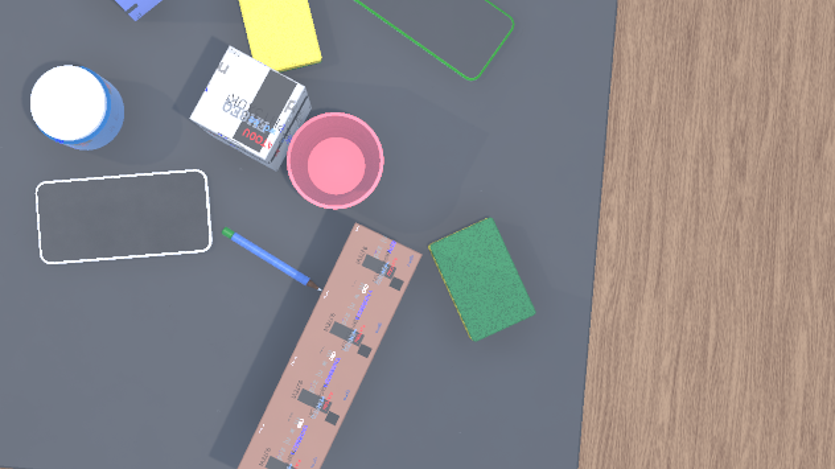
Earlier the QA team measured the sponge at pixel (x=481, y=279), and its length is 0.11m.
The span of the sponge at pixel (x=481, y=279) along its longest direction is 0.11m.
